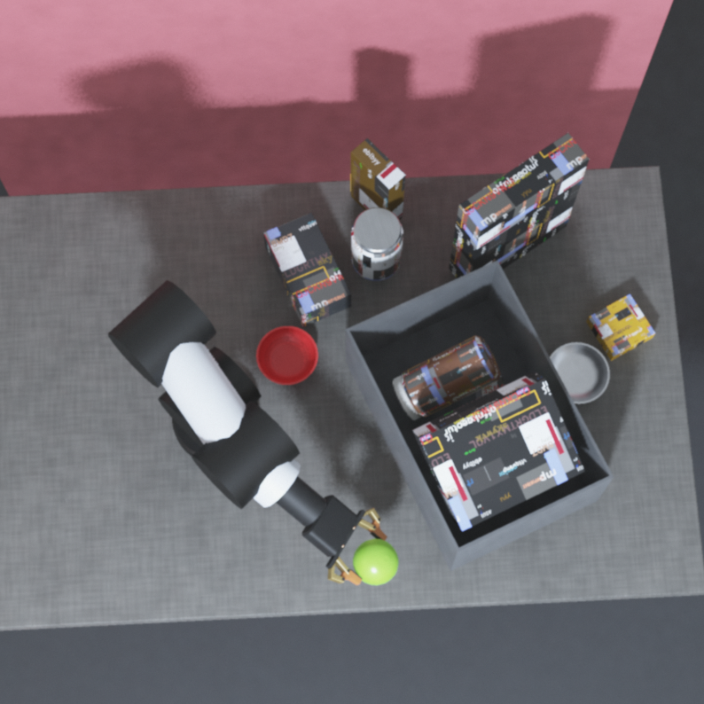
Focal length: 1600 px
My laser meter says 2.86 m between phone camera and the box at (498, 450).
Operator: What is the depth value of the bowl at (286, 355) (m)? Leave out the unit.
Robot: 3.16
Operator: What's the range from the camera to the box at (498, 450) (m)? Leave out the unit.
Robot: 2.86
